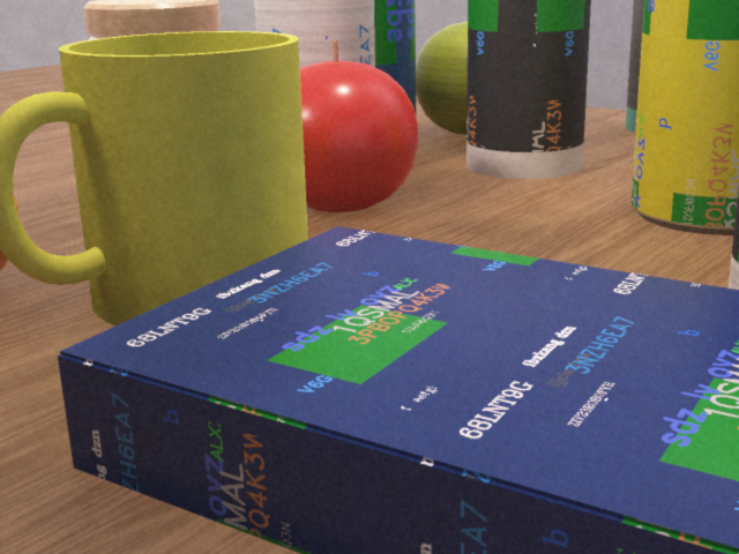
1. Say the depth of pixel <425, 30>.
127.7 inches
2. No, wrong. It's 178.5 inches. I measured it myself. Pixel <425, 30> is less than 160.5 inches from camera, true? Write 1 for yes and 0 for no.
0
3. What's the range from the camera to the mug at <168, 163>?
17.3 inches
